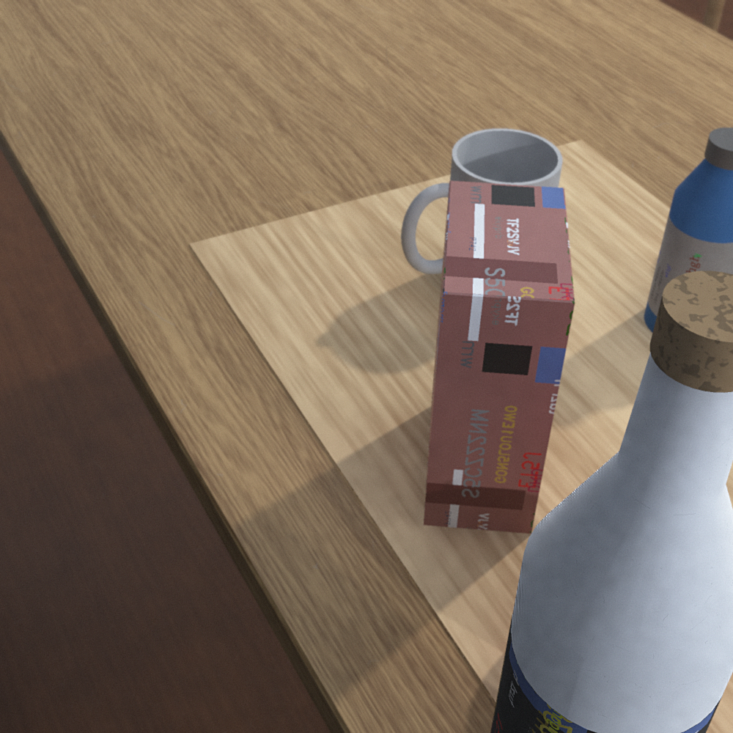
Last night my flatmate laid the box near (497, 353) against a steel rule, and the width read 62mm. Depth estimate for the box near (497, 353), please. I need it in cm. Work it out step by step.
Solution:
True size ≈ 6.2 cm (from the question)
Endpoints: (435, 351), (563, 362)
Size in the image = √((563 - 435)² + (362 - 351)²) = 128 px
Focal length ≈ 1060 px
Distance from the camera = focal length × true size / size in the image = 1060 × 6.2 / 128 = 51.3 cm
